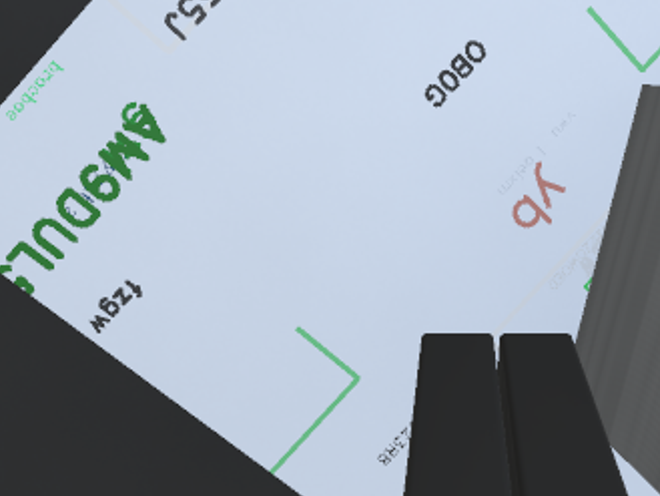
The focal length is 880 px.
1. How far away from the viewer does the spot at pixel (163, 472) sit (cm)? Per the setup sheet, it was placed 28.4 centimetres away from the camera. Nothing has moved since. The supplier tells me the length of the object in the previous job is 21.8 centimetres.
28.4 cm
